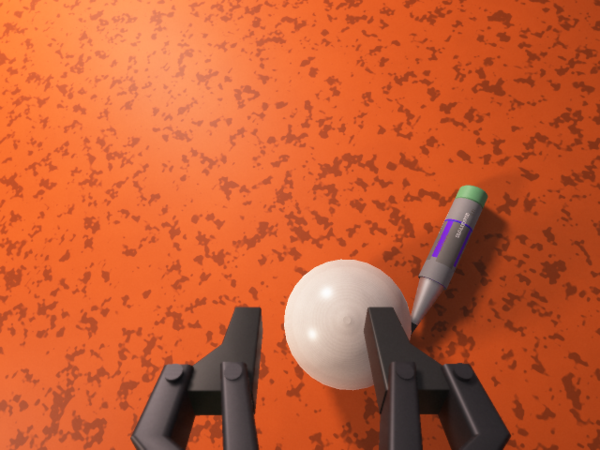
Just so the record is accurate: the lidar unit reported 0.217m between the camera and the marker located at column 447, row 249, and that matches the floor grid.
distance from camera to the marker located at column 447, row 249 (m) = 0.217
